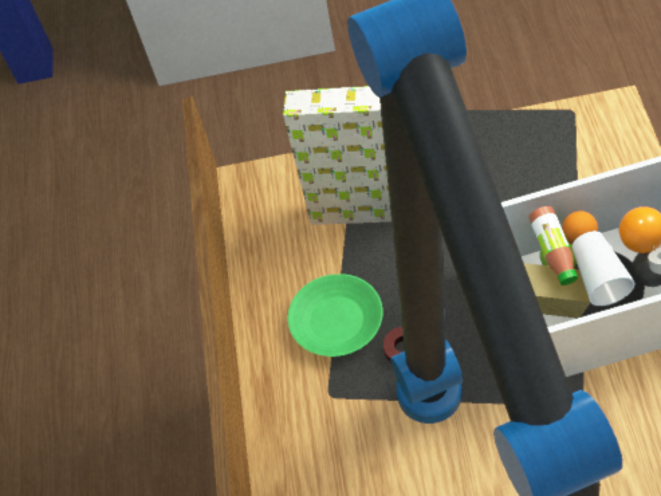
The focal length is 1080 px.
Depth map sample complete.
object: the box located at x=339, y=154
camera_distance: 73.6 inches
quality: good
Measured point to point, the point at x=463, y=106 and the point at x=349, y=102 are 30.1 inches apart.
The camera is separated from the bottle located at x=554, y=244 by 69.4 inches.
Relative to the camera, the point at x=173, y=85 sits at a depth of 139.4 inches.
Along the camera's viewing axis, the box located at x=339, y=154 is 73.6 inches out.
